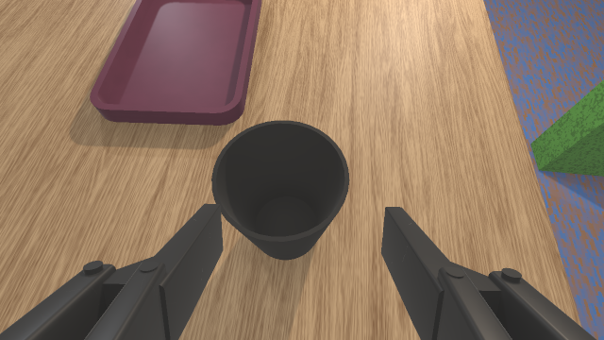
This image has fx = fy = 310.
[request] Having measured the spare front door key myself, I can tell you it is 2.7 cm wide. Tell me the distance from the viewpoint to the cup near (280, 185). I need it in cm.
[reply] 29
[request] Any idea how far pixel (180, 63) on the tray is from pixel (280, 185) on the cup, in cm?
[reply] 22.7
